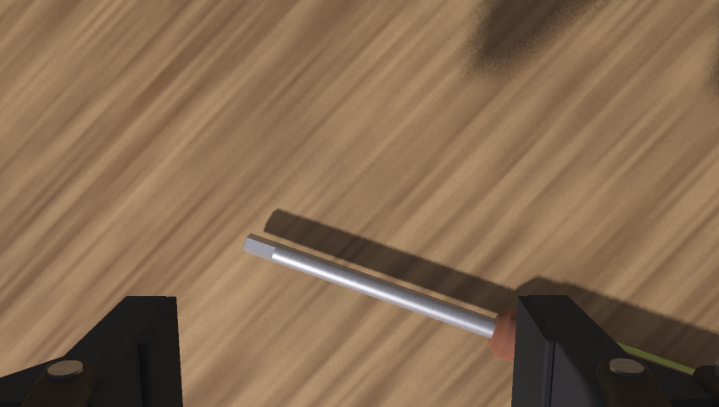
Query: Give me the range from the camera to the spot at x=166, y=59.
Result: roughly 24.1 centimeters
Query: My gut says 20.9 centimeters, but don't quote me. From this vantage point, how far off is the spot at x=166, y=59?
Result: roughly 24.1 centimeters
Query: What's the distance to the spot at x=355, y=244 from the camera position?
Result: roughly 23.1 centimeters
